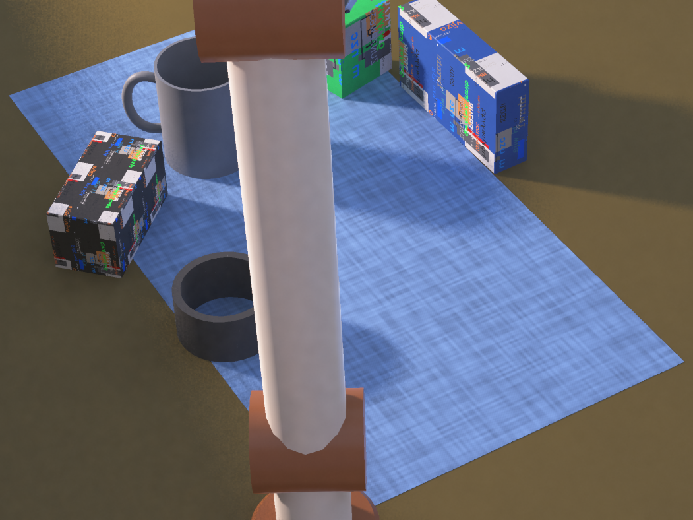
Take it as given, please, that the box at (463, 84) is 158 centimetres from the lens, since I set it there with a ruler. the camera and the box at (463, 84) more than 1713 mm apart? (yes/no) no
